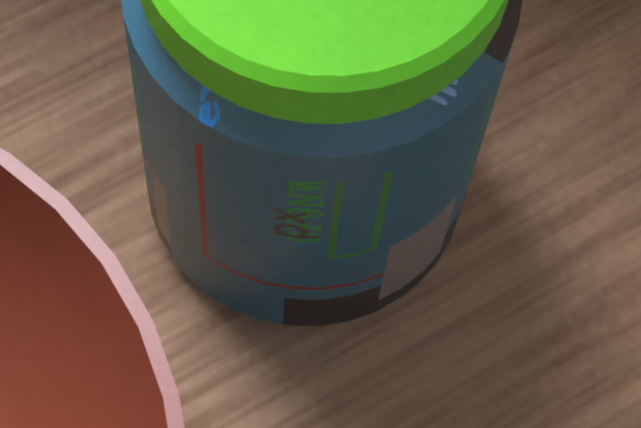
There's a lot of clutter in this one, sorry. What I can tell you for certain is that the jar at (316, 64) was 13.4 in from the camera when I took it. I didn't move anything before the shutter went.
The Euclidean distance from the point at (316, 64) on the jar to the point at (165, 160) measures 3.1 in.
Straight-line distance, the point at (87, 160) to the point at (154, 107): 4.6 in.
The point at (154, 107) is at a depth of 15.1 in.
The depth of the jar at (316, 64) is 13.4 in.
